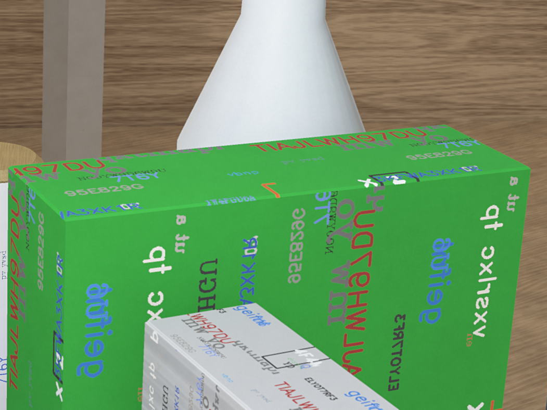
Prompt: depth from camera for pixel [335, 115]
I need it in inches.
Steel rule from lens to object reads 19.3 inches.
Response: 19.3 inches

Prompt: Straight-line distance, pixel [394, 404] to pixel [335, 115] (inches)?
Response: 3.6 inches

